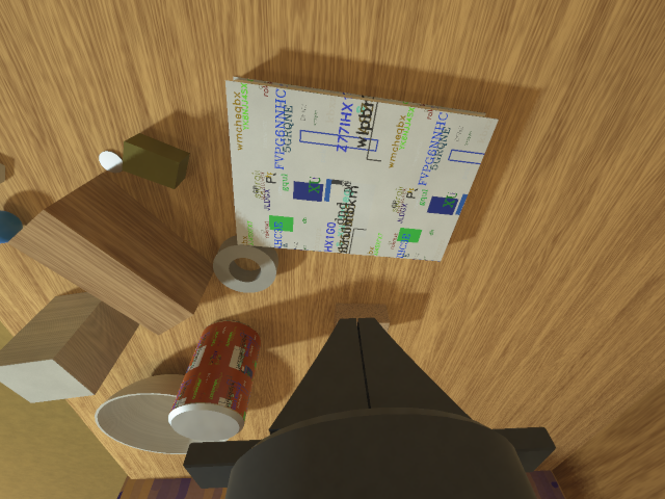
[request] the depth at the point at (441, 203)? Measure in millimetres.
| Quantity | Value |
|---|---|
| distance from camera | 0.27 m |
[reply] 270 mm
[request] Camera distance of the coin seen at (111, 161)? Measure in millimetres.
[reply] 265 mm
